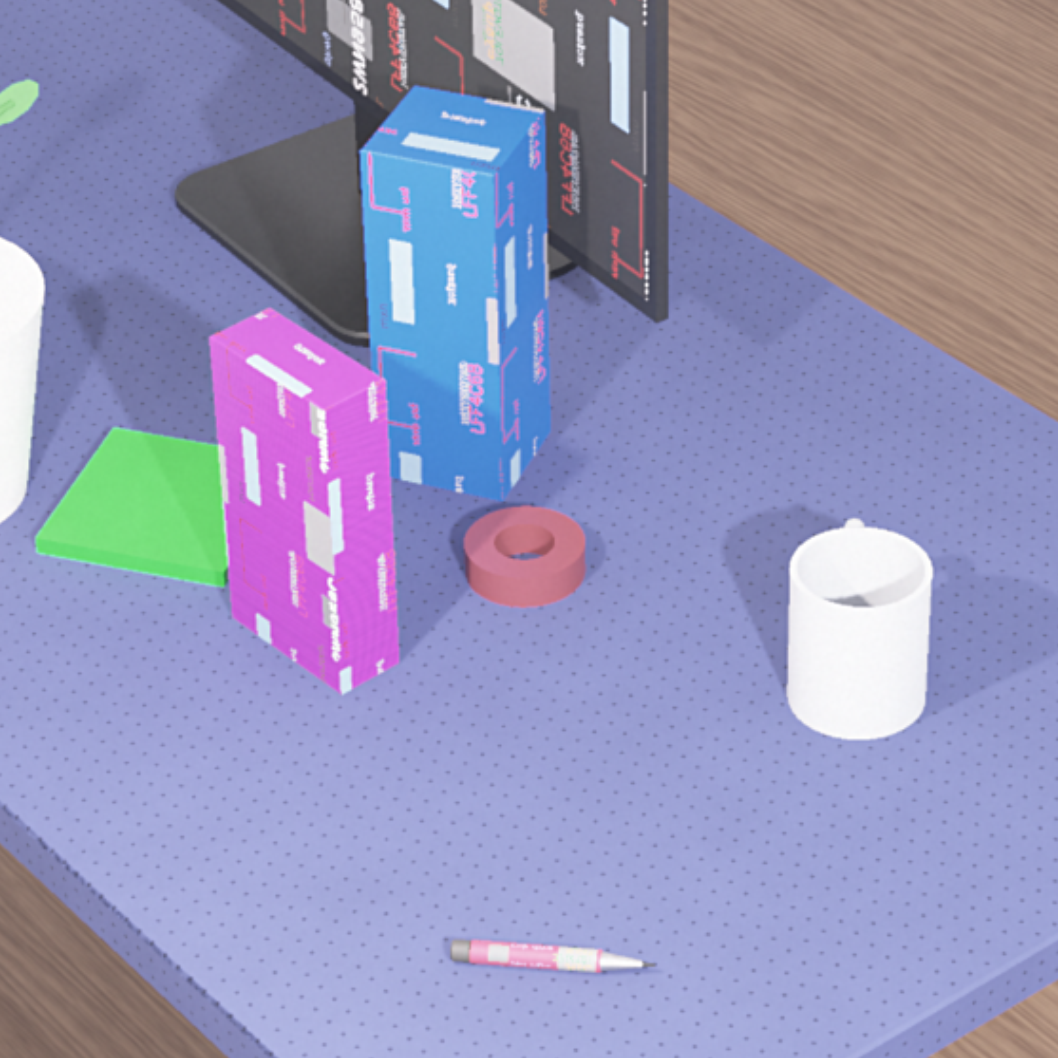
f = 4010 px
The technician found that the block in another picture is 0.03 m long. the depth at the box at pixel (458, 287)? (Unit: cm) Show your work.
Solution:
Real size ≈ 21.7 cm
Opposite edges: (451, 93), (460, 490)
Apparent size = √((460 - 451)² + (490 - 93)²) = 397 px
Distance = focal length × real size / apparent size = 4010 × 21.7 / 397 = 219.2 cm
